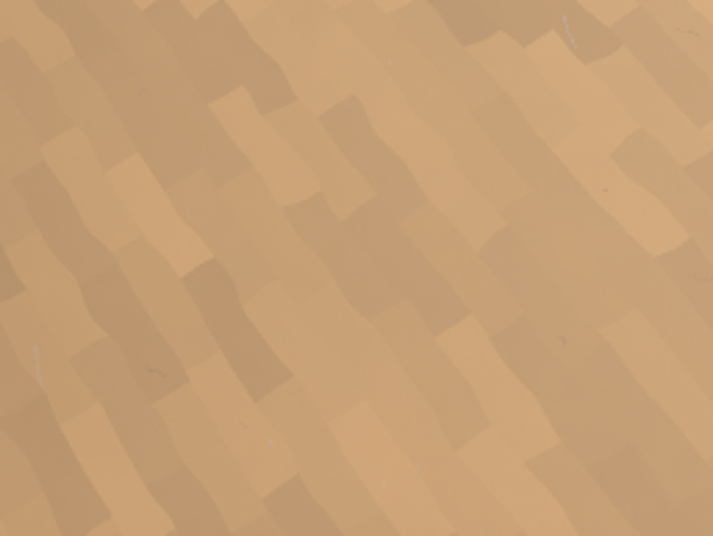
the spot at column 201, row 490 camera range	236 millimeters.
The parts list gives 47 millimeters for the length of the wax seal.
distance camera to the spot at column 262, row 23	283 millimeters.
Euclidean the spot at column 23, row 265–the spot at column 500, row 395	130 millimeters.
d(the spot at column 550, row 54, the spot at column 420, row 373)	99 millimeters.
